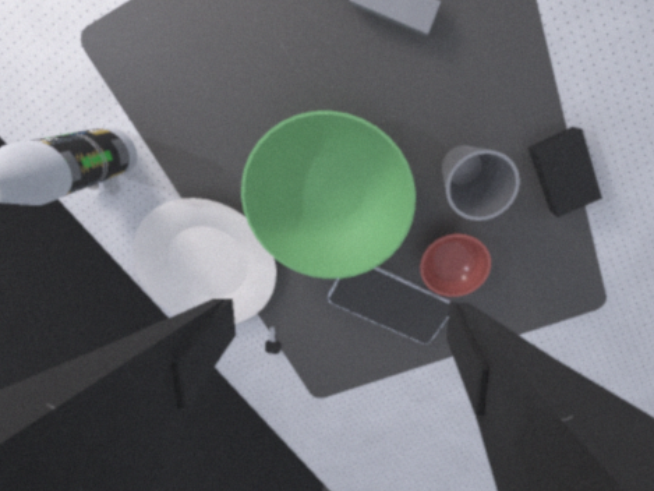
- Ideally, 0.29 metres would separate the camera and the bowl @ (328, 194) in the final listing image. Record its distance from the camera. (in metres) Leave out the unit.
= 0.441
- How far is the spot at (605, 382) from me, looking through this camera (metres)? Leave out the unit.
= 0.511
